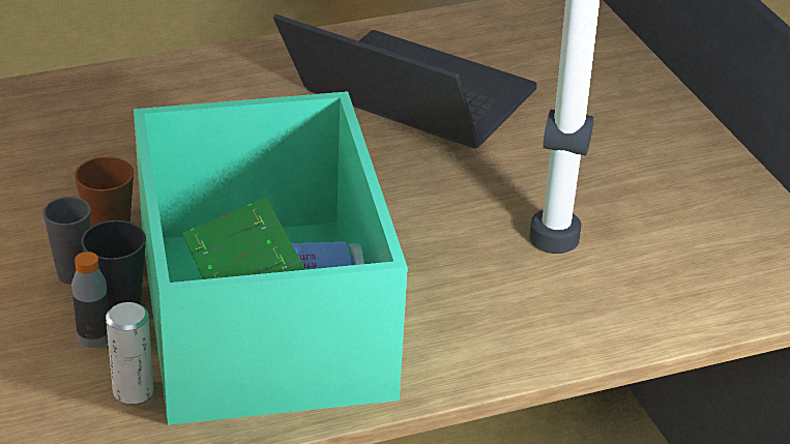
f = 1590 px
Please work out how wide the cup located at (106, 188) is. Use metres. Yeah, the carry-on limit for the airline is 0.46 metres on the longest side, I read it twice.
0.07
